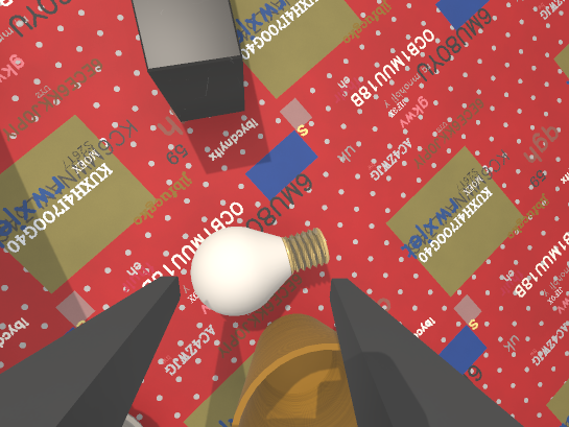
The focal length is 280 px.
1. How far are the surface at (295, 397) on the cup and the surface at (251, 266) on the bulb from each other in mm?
118
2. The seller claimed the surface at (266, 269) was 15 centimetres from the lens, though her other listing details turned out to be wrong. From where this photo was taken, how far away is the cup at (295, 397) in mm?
203
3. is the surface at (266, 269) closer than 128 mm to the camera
Nope
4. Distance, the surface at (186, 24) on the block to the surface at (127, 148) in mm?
99
